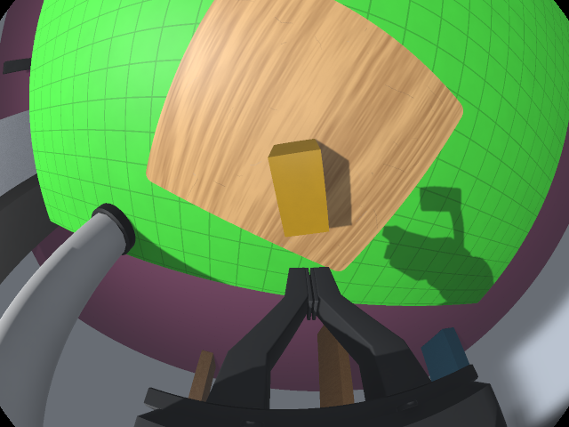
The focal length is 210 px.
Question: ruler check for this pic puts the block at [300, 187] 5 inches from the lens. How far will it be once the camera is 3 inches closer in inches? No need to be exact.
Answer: 2

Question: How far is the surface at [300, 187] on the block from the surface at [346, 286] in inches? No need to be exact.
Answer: 6

